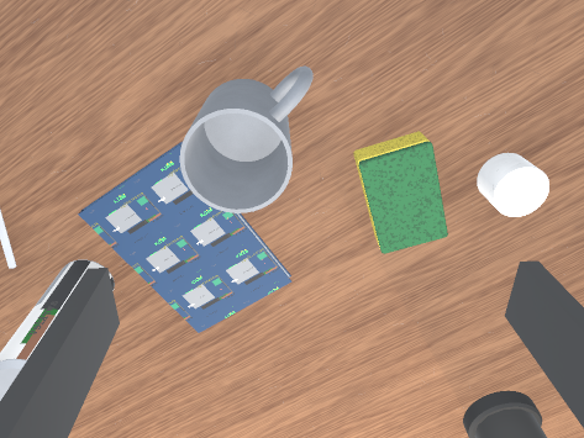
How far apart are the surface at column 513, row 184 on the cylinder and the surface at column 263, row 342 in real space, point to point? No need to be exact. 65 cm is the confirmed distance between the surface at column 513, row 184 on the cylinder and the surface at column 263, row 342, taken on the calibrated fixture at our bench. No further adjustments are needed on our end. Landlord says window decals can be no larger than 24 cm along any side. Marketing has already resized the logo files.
65 cm
